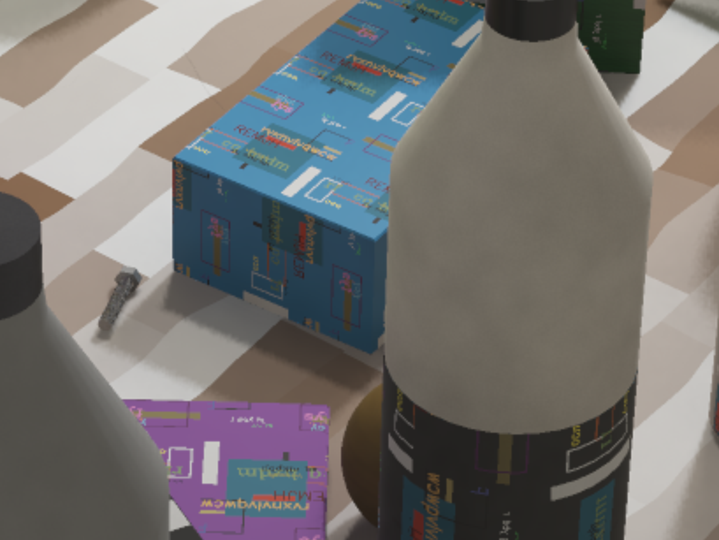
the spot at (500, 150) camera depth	4.6 ft
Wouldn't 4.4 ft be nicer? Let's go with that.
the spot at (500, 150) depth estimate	4.6 ft
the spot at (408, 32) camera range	6 ft
